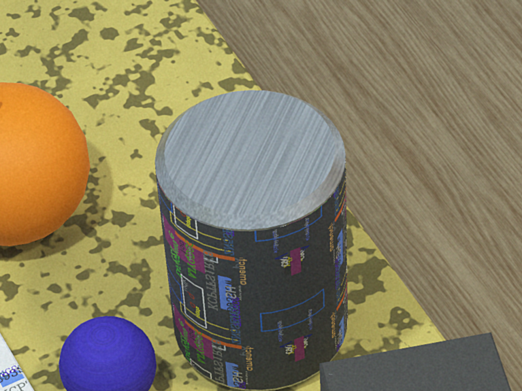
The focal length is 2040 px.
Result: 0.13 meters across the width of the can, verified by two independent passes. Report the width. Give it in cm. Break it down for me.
True size ≈ 13.0 cm (given)
No estimate is needed, so the answer is 13.0 cm.
